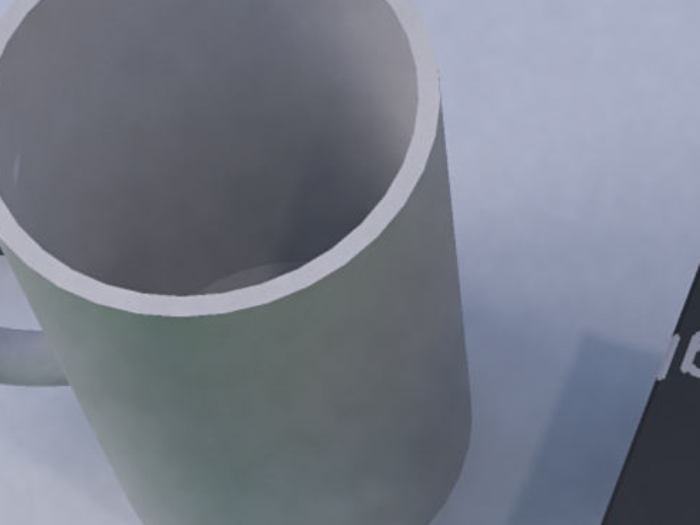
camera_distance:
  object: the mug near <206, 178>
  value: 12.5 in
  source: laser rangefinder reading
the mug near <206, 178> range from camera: 12.5 in.
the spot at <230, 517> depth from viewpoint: 11.7 in.
